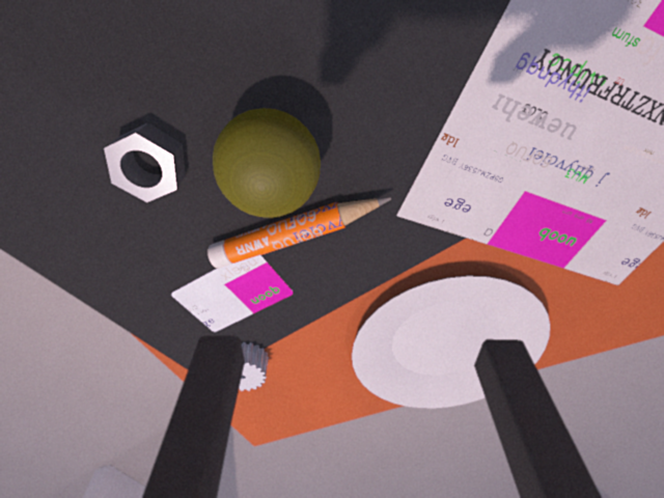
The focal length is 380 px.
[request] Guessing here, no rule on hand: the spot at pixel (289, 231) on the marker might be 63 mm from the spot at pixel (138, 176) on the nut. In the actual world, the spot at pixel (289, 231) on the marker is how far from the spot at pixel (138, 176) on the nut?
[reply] They're about 102 mm apart.
